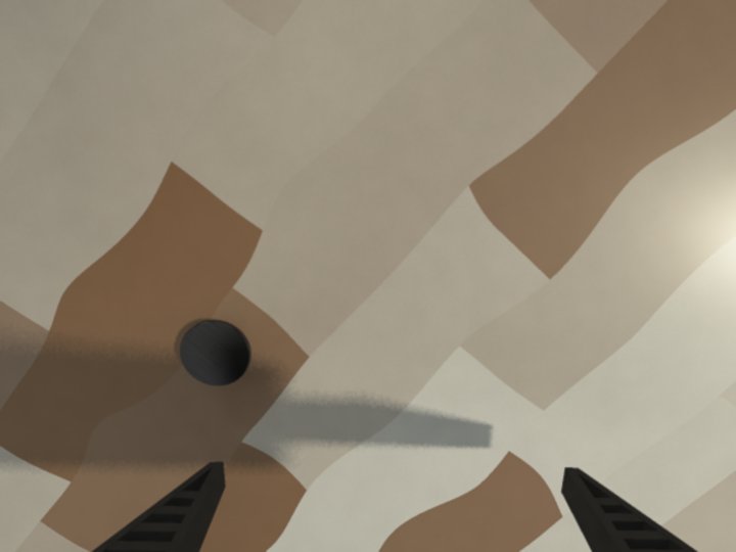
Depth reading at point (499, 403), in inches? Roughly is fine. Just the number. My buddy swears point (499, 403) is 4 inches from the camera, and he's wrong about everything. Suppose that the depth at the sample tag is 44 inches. 5
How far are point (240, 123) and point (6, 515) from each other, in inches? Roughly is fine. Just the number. 6
